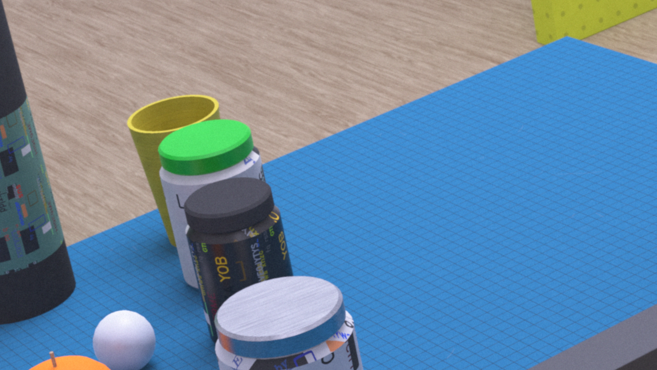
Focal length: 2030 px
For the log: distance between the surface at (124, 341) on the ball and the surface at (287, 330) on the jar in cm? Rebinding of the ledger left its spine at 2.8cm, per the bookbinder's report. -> 24.8cm.
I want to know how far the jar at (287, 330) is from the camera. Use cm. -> 114.6cm.
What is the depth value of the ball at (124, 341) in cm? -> 136.5cm.
